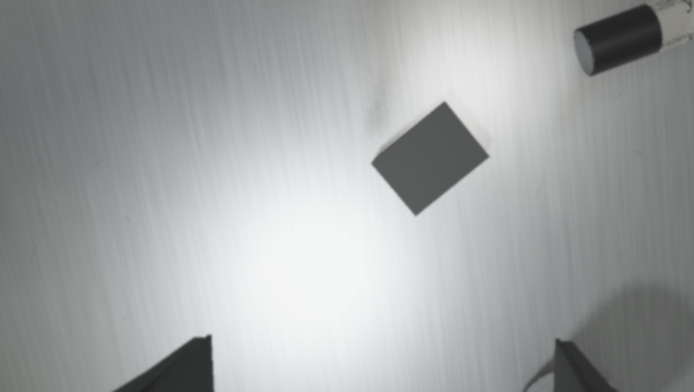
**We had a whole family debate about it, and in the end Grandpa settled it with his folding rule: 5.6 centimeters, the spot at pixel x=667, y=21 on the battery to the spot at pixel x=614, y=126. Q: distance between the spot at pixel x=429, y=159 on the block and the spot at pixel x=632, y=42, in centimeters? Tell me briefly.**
I get 10.8 centimeters.

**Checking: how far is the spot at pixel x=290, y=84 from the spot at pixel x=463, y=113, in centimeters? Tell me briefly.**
It comes to 8.9 centimeters.

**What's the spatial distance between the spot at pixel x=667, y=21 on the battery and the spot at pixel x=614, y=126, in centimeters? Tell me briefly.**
I get 5.6 centimeters.

